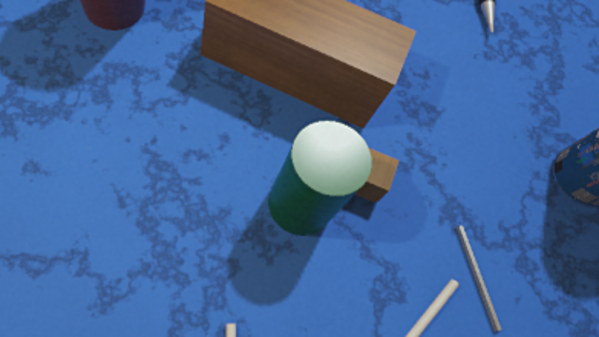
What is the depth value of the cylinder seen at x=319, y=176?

Somewhere near 13.3 inches.

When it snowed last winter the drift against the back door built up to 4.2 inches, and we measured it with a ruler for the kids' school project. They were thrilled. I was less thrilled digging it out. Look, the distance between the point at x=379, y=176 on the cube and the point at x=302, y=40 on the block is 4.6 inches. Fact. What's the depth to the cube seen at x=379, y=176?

16.3 inches.

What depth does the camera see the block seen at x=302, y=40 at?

15.6 inches from the camera.

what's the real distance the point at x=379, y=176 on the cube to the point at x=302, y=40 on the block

4.6 inches

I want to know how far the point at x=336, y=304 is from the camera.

It's 15.7 inches away.

